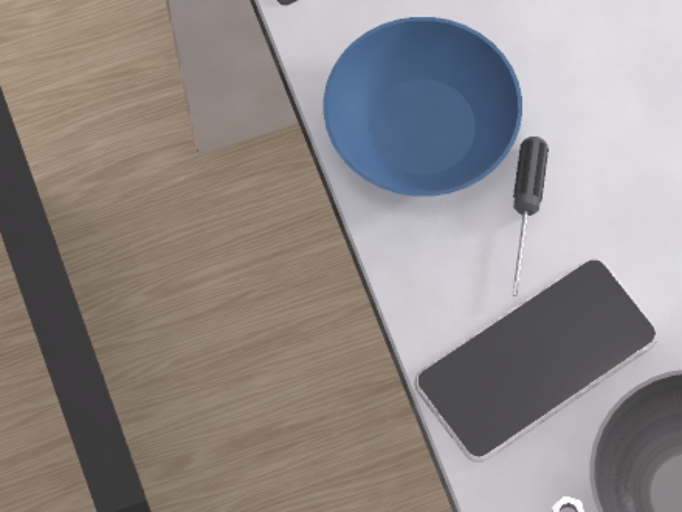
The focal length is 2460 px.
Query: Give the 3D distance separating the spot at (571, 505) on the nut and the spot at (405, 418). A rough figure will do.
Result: approx. 1 m
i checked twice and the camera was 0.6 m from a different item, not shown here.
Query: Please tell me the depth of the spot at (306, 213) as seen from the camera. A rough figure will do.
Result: approx. 2.7 m
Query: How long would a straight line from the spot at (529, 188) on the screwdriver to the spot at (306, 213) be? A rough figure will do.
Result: approx. 1 m
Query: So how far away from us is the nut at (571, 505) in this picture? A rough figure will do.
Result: approx. 1.6 m
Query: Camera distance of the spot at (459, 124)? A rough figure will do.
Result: approx. 1.7 m
